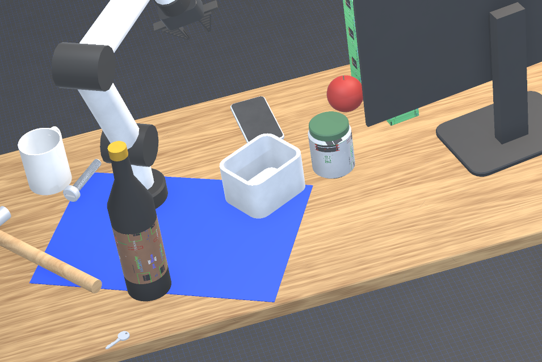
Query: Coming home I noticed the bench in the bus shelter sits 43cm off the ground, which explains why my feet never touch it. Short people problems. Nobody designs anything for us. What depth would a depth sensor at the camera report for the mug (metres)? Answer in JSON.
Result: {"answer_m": 2.93}
